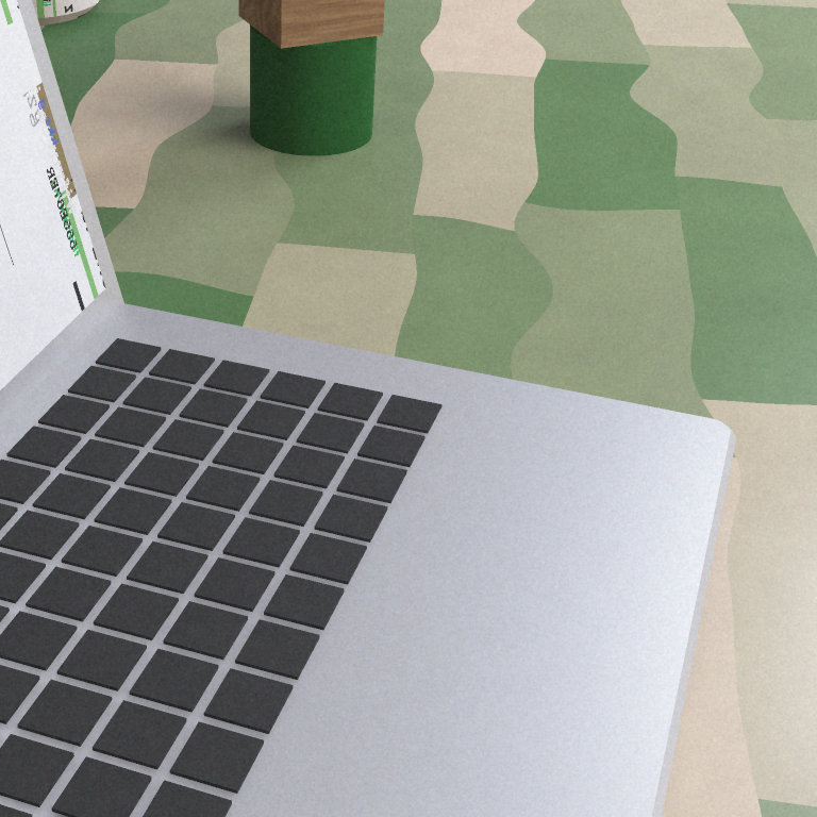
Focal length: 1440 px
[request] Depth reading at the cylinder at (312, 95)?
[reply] Looks like 62.7 centimeters.
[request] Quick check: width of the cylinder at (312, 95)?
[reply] 5.5 centimeters
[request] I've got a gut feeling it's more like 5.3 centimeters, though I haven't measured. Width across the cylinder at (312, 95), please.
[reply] The cylinder at (312, 95): about 5.5 centimeters.
